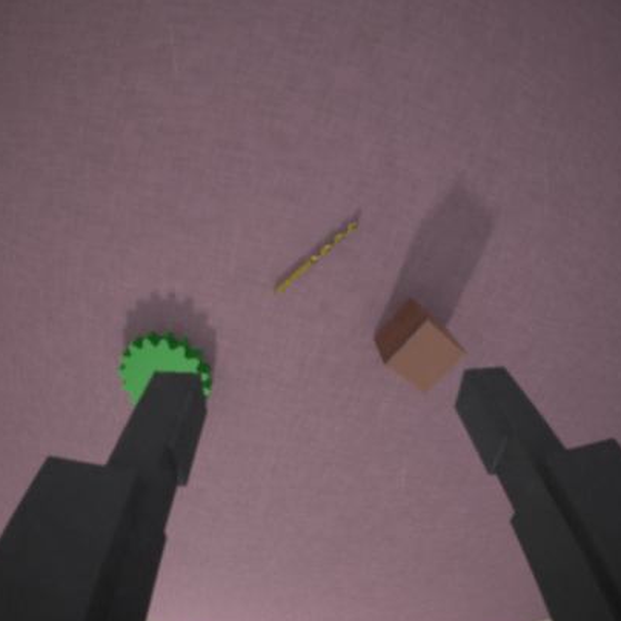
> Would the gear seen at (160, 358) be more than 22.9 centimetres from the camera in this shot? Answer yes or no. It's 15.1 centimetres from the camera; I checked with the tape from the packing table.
No
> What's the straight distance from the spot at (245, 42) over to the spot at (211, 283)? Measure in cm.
About 9.6 centimetres
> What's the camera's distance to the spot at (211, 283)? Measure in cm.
About 14.9 centimetres
